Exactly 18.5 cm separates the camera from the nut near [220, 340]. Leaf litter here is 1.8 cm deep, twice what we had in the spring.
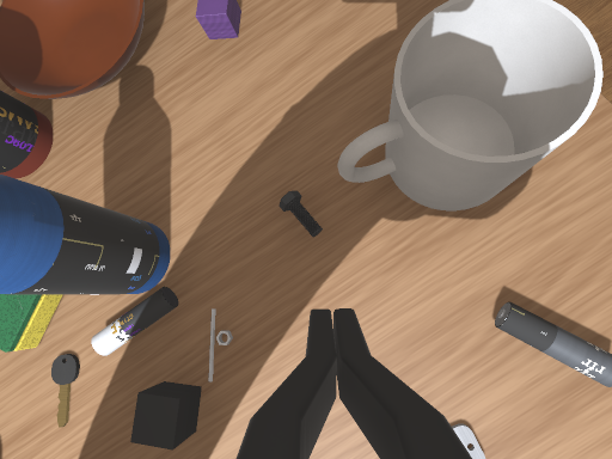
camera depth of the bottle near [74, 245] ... 13.6 cm.
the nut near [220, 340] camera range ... 18.5 cm.
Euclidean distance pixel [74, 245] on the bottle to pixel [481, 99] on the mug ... 20.6 cm.
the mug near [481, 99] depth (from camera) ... 18.2 cm.
